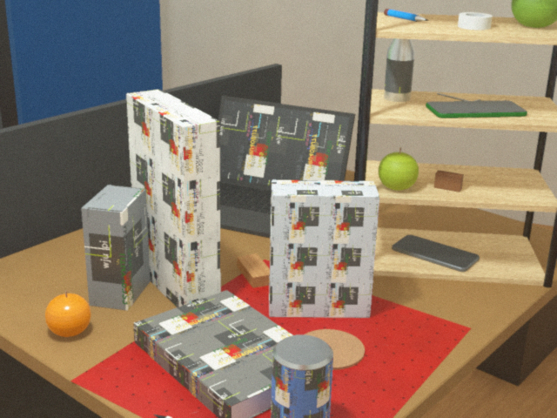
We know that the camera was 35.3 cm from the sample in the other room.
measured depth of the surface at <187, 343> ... 109.8 cm.
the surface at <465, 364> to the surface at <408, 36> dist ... 49.8 cm.
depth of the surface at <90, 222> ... 119.2 cm.
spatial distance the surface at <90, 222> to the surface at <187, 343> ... 24.8 cm.
